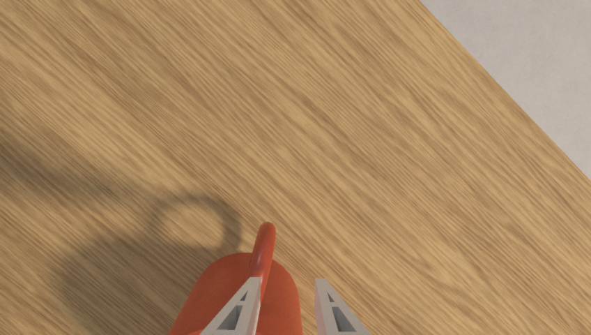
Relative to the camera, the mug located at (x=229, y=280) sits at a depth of 8in.
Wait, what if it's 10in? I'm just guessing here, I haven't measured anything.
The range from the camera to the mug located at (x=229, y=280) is 8in.
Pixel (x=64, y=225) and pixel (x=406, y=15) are 11in apart.
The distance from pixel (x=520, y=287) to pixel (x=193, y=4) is 12in.
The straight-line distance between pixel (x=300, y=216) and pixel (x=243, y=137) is 3in.
